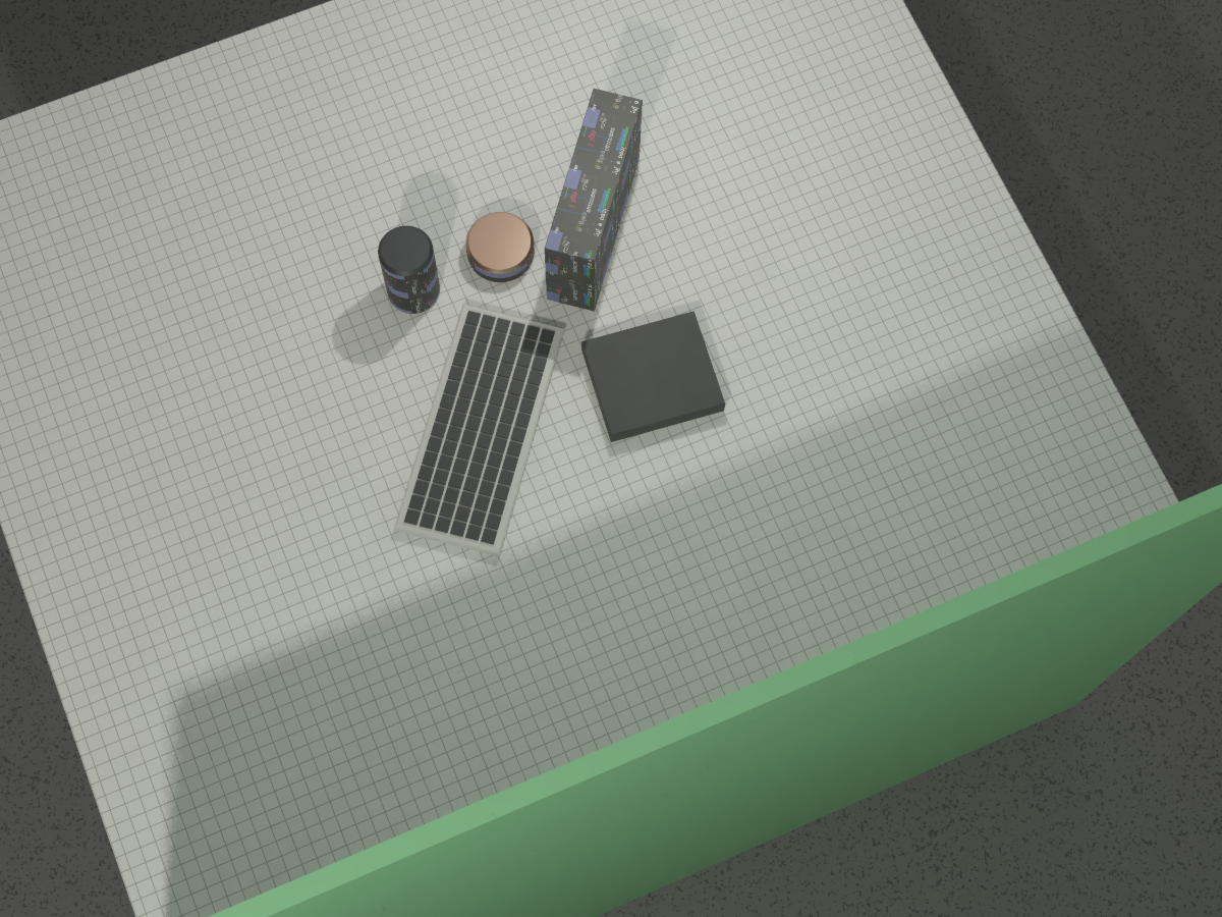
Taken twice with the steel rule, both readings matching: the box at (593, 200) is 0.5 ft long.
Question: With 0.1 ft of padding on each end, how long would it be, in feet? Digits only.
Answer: 0.7

